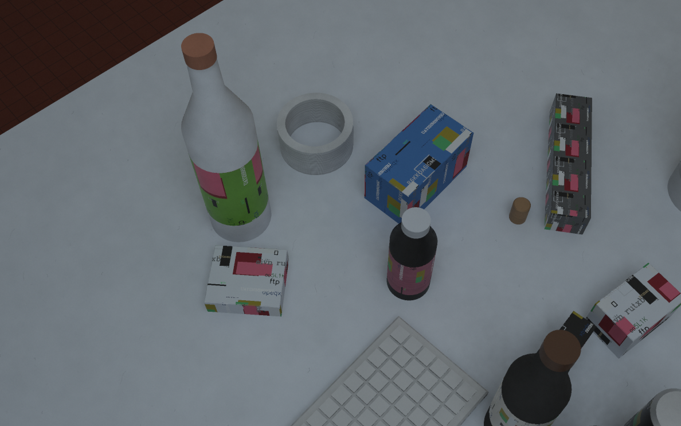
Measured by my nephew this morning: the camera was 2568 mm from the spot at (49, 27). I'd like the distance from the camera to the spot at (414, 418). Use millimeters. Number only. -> 1006
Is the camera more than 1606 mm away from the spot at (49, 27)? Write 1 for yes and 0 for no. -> 1
